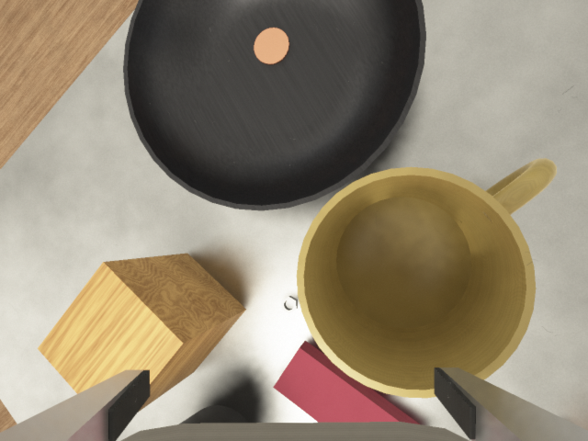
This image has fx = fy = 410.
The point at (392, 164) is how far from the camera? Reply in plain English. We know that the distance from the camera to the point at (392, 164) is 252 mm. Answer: It's 252 mm.
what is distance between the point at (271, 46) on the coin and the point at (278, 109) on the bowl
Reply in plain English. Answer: I get 42 mm.
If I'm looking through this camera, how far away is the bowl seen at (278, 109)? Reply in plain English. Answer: That's 266 mm.
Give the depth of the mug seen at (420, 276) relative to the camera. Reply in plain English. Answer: The depth is 243 mm.
